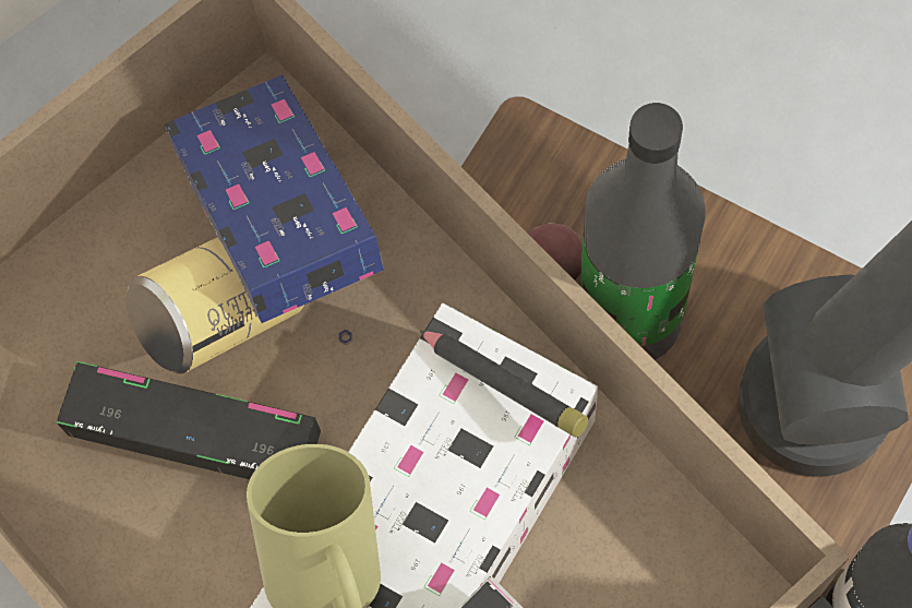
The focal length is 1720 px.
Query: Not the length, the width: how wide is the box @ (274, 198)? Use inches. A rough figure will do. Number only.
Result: 4
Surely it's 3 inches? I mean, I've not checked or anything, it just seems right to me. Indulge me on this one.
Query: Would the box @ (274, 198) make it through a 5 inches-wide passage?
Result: Yes
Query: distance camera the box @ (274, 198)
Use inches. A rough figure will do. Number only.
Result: 47
